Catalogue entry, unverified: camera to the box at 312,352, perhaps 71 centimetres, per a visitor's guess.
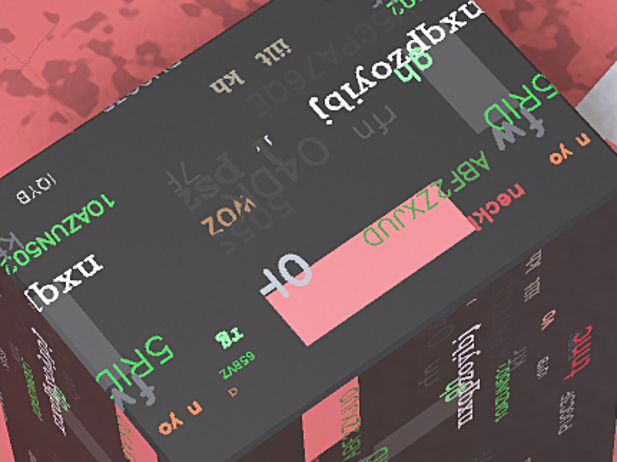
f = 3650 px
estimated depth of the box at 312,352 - 58.5 centimetres
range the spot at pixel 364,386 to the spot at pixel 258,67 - 6 centimetres
